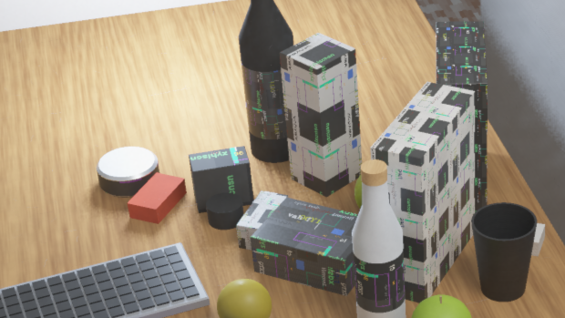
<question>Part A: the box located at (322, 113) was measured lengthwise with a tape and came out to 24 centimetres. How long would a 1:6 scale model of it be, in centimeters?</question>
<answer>That would be 4 cm.</answer>
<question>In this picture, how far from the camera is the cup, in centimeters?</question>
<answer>It's 185 cm away.</answer>
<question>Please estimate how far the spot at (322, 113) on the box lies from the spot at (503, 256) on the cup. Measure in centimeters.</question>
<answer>37 cm</answer>
